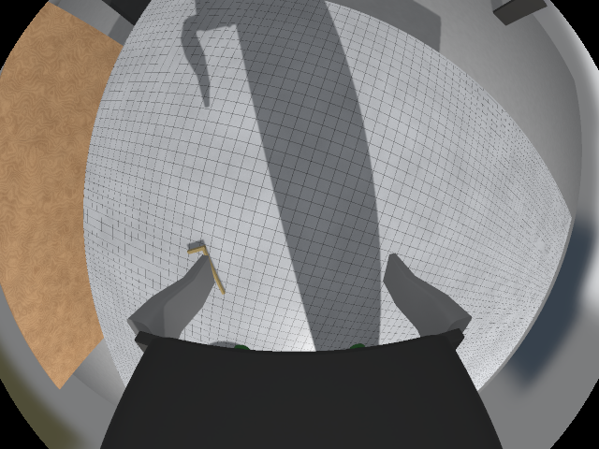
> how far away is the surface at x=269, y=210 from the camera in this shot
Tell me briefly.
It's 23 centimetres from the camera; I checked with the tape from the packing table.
It's 23 centimetres.
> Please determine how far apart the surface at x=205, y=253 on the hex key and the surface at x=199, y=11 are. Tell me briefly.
I get 34 centimetres.
